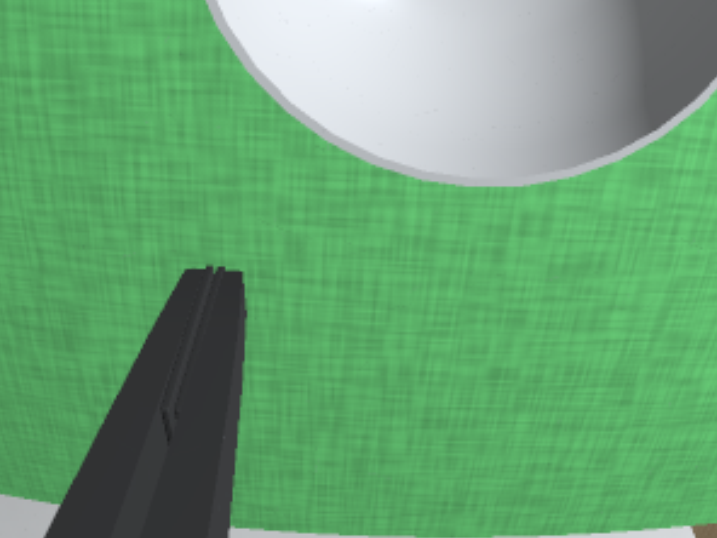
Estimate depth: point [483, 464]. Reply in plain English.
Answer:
Measured from the camera, point [483, 464] is 398 mm away.
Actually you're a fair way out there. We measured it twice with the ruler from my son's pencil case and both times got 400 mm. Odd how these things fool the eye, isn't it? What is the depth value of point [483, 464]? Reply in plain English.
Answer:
The distance between the lens and point [483, 464] is 400 mm.
